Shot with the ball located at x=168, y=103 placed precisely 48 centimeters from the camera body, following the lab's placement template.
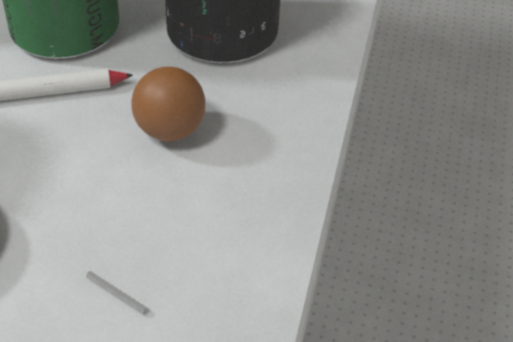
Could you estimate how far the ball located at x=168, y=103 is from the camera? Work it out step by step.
Distance from the camera ~ 48.0 cm (your figure)
There's nothing to calculate: the depth is 48.0 cm.
